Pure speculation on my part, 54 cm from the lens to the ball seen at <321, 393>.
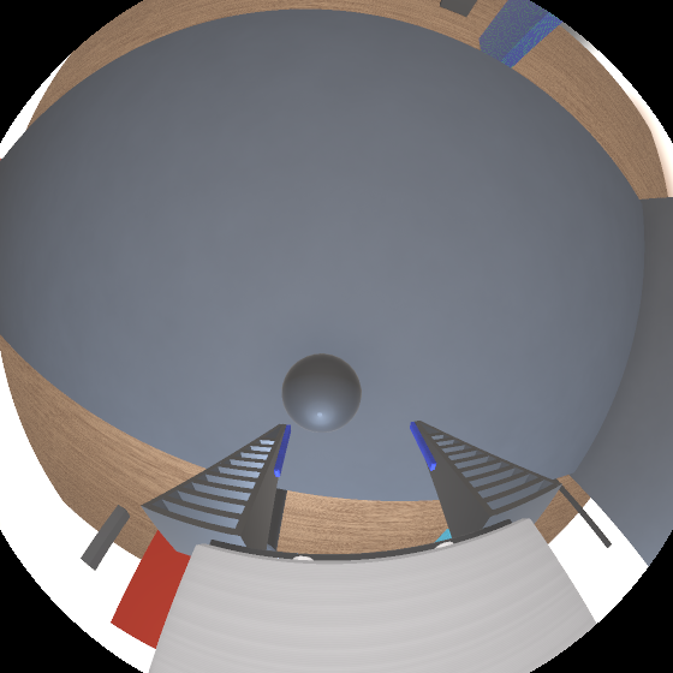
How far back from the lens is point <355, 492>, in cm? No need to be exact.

Around 23 cm

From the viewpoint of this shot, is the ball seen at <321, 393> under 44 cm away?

Yes

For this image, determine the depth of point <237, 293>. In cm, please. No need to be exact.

Around 18 cm

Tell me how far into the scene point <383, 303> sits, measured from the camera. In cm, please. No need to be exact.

Around 18 cm

